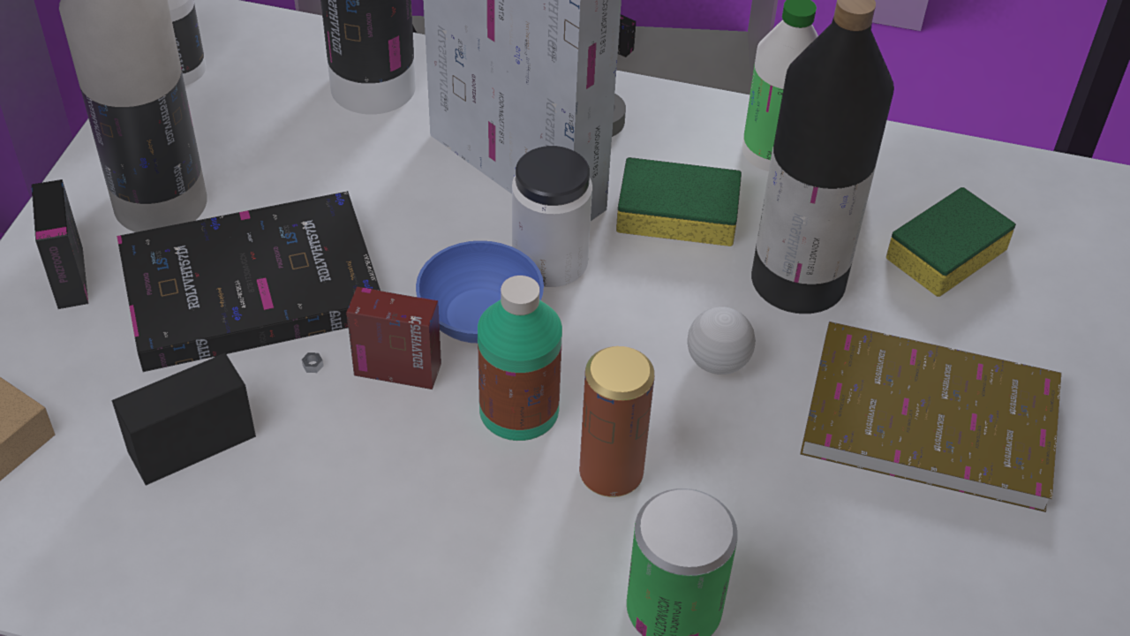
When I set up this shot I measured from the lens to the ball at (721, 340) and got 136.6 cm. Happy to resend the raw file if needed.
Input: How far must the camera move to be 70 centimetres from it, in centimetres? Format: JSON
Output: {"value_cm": 66.6}
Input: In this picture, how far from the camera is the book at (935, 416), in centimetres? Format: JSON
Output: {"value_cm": 135.9}
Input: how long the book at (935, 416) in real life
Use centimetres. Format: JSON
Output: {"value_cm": 21.7}
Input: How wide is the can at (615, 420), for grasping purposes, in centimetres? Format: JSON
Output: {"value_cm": 5.4}
